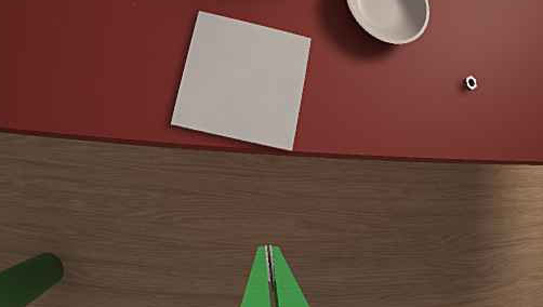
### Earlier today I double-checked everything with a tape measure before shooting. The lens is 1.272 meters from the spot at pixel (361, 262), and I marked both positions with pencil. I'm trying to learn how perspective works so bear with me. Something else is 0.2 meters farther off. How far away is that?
1.472 meters

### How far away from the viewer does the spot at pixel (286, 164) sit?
Roughly 1.246 meters

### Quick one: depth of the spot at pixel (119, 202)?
Roughly 1.134 meters

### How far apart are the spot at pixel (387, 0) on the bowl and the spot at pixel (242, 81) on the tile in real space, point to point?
Roughly 0.195 meters

